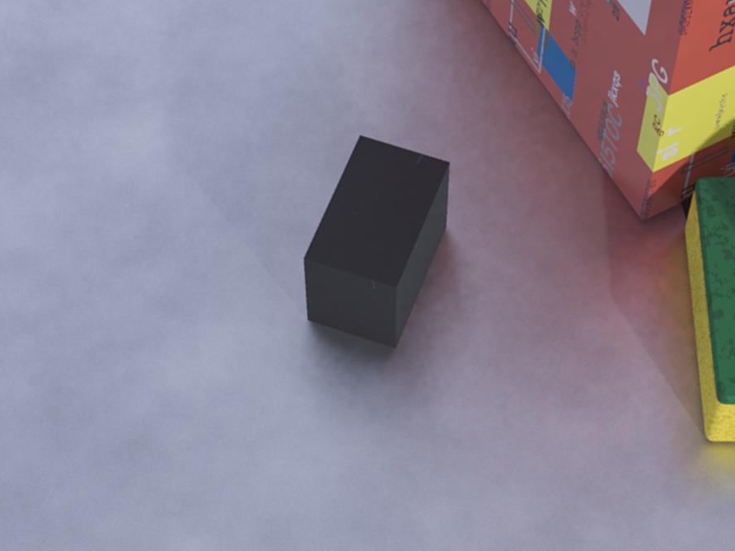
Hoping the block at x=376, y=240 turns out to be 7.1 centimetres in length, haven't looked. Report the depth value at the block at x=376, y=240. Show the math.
Actual size ≈ 7.7 cm
Edges: (338, 330), (412, 151)
Size in the image = √((412 - 338)² + (330 - 151)²) = 194 px
Focal length ≈ 1960 px
Distance = focal length · actual size / size in the image = 1960 · 7.7 / 194 = 77.8 cm
